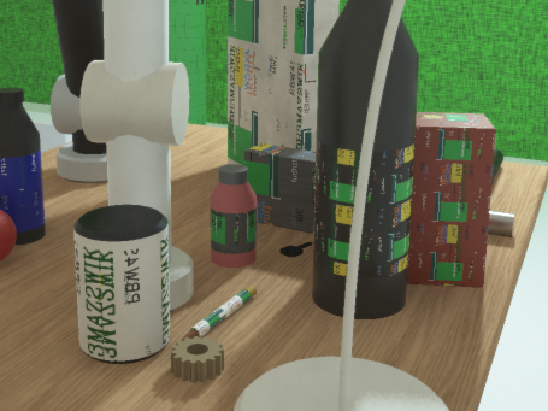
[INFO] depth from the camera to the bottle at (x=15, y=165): 836 mm.
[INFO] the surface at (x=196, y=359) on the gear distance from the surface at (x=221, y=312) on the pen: 93 mm.
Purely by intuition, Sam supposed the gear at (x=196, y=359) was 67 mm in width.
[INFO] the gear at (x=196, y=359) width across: 40 mm.
